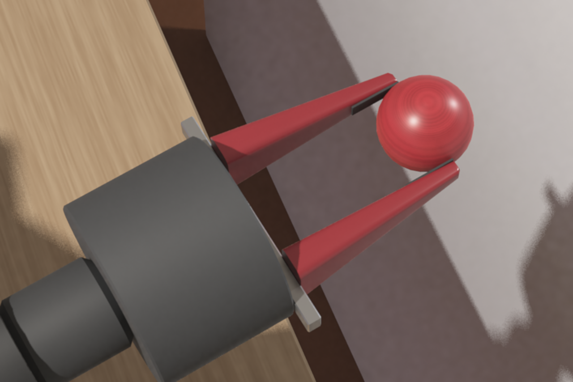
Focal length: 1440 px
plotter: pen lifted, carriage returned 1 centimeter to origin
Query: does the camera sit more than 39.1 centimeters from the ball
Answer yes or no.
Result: Yes.
